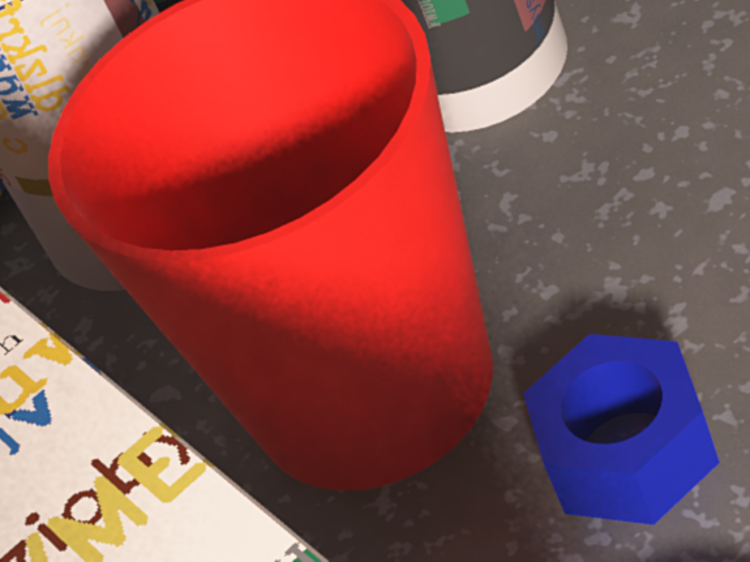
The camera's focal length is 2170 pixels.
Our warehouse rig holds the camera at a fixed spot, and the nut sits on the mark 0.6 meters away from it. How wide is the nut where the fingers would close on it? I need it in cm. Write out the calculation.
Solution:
Distance ≈ 60.0 cm (given)
Opposite edges: (541, 456), (699, 403)
Size in the image = sqrt((699 - 541)^2 + (456 - 403)^2) = 167 px
Actual size = distance * size in the image / focal length = 60.0 * 167 / 2170 = 4.6 cm
